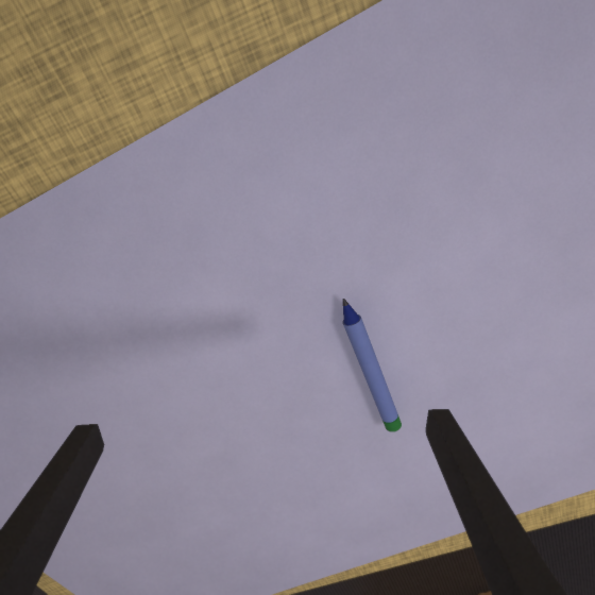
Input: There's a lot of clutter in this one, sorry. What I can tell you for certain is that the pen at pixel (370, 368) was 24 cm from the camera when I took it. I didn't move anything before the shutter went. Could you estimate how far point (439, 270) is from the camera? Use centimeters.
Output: 23
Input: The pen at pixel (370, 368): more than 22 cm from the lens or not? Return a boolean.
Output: True
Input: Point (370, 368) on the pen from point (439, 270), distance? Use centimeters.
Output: 7
